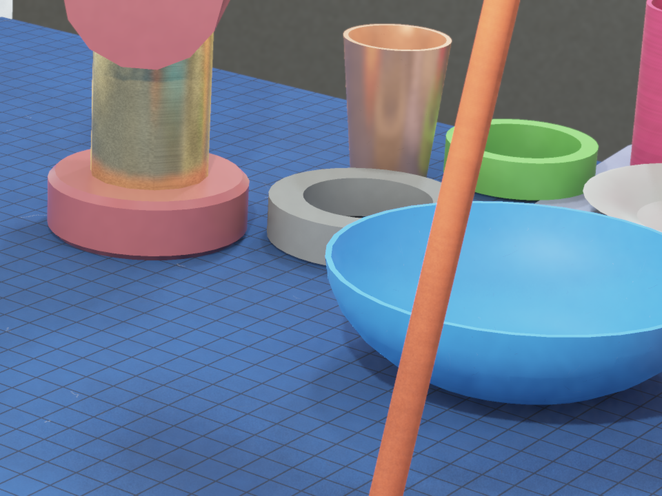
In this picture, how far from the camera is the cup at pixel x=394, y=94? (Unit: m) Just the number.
1.384
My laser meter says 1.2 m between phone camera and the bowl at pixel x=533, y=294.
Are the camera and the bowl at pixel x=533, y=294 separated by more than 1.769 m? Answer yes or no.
no
